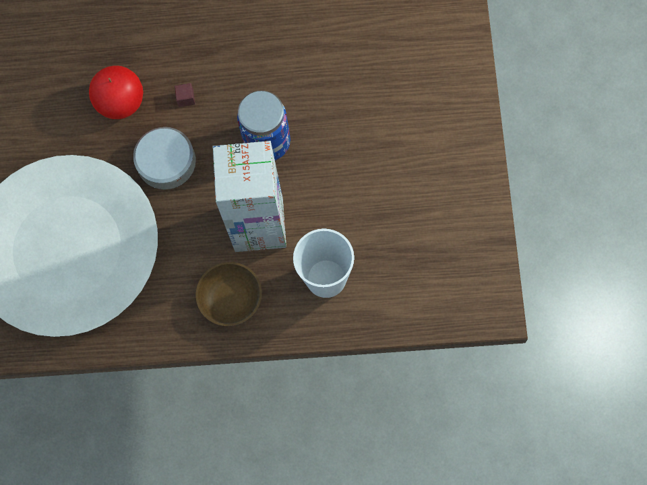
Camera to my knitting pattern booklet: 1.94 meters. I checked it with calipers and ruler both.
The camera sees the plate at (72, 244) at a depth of 1.57 meters.
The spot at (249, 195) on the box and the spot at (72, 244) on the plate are 0.34 meters apart.
